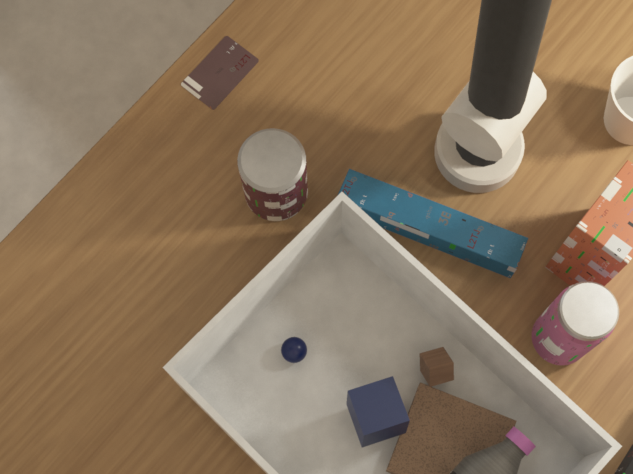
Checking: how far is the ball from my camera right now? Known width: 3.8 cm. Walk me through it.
Real size ≈ 3.8 cm, as given
Endpoints: (281, 349), (306, 349)
Apparent size = 306 − 281 = 25 px
Focal length ≈ 1060 px
Distance = focal length × real size ÷ apparent size = 1060 × 3.8 ÷ 25 = 161.1 cm
